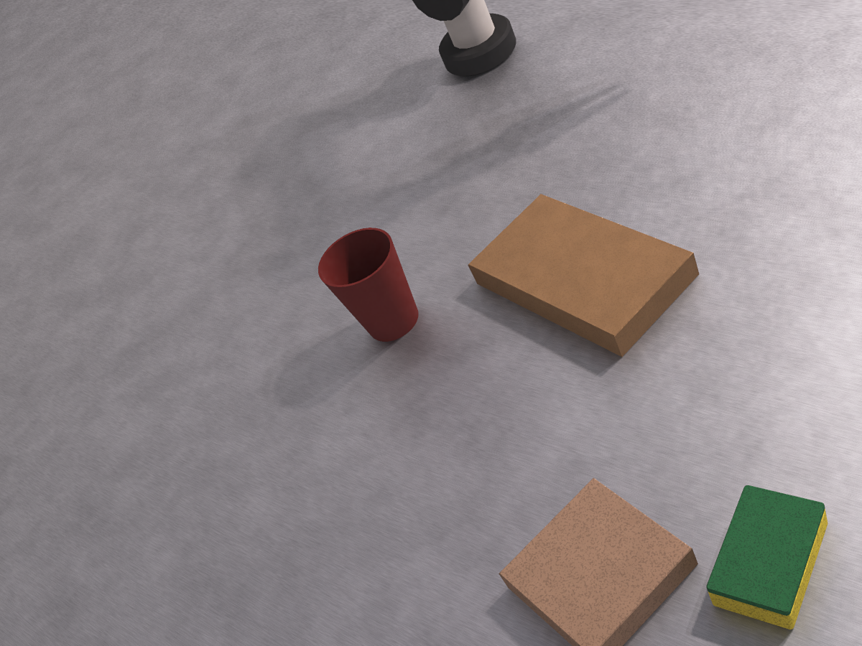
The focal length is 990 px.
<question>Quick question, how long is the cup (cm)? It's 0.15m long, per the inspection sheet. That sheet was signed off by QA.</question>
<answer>15</answer>
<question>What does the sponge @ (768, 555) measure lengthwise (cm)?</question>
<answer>12</answer>
